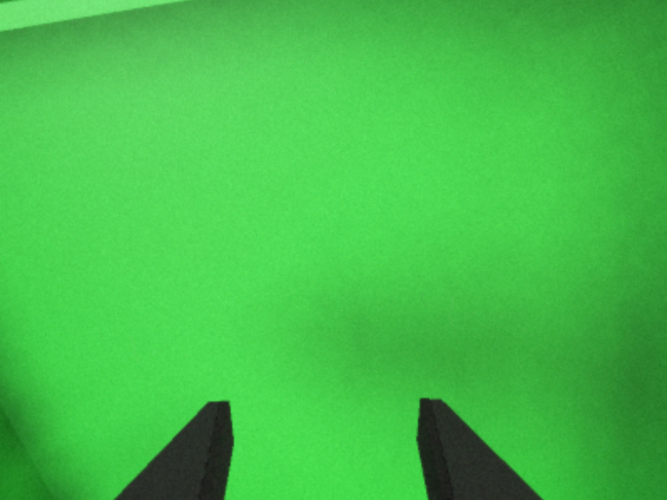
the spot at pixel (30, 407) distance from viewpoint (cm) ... 22.9
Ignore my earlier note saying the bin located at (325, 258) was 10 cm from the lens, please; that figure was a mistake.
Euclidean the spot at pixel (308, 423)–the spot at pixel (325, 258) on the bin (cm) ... 7.5
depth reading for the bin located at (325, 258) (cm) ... 20
